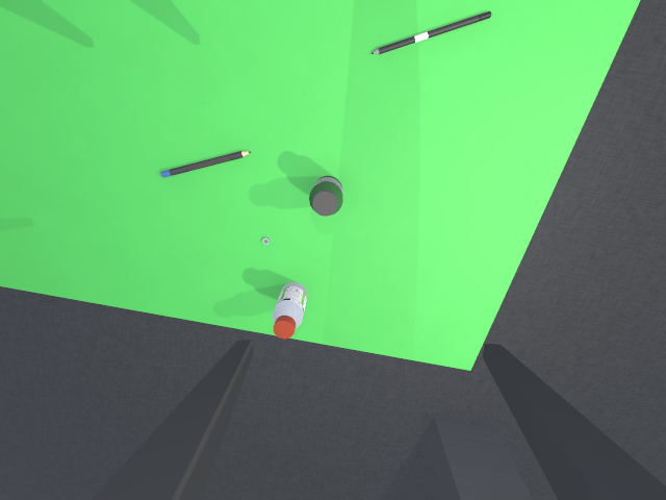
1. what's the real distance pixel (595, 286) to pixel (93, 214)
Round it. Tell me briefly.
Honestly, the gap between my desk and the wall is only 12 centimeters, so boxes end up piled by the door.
Around 176 centimeters, point to point.
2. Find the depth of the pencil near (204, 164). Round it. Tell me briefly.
Maybe 43 centimeters.
